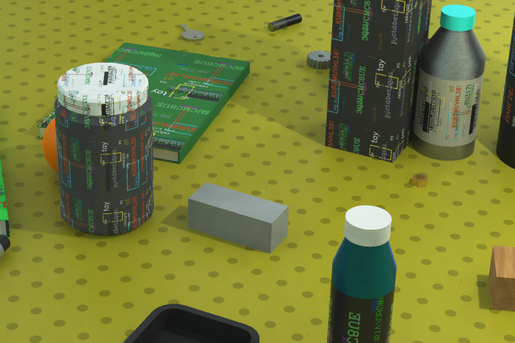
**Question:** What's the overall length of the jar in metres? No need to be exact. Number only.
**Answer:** 0.14

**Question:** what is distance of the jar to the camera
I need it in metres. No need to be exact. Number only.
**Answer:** 0.95

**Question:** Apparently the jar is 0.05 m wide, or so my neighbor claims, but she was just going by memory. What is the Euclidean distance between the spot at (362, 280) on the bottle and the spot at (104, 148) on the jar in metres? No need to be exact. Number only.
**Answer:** 0.26

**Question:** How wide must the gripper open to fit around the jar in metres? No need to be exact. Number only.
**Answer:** 0.08

